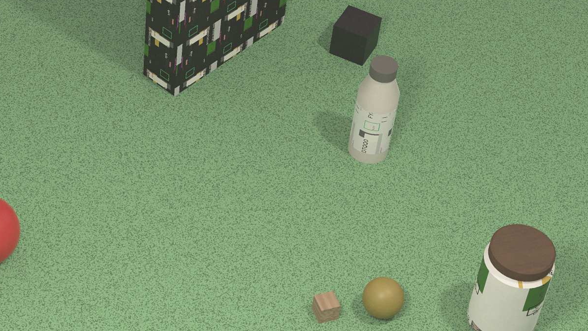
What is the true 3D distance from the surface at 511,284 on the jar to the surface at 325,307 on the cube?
Approximately 19 centimeters
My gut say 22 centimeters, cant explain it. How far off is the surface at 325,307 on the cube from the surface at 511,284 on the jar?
Approximately 19 centimeters
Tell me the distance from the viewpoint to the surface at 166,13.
Approximately 170 centimeters
